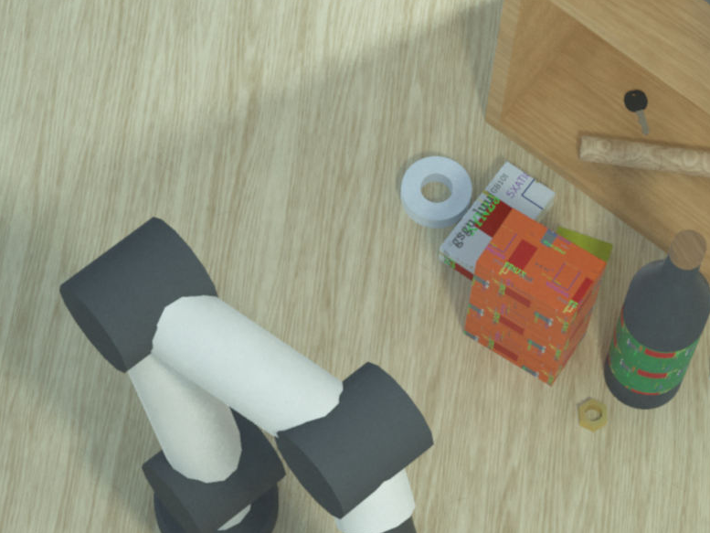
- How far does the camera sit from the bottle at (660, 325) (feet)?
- The bottle at (660, 325) is at a depth of 7.2 ft.
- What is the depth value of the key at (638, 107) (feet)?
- The distance from the camera to the key at (638, 107) is 8.1 ft.
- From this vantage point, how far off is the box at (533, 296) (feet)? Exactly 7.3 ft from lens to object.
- Measured from the camera, the box at (533, 296) is 7.3 ft away.
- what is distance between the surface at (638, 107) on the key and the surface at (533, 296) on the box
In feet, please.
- In the real scene, the surface at (638, 107) on the key and the surface at (533, 296) on the box are separated by 1.1 ft, point to point.
